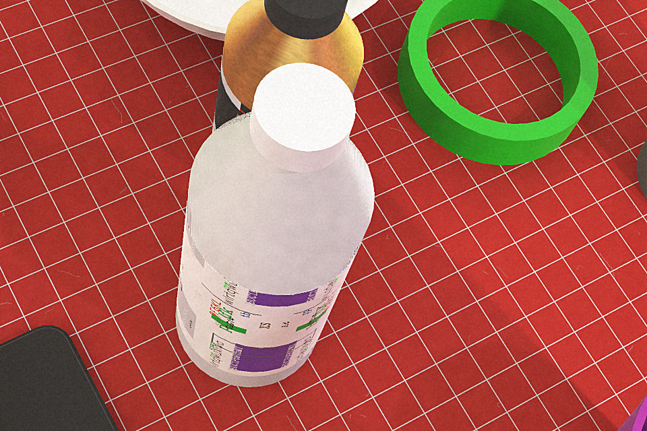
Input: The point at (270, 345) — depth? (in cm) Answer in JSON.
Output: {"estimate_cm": 42.4}
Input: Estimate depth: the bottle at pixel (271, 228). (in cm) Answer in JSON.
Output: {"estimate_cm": 35.1}
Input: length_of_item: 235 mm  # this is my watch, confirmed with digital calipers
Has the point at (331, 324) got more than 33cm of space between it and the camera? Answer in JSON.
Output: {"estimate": true}
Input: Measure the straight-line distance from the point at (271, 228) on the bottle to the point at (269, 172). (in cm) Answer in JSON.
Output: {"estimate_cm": 2}
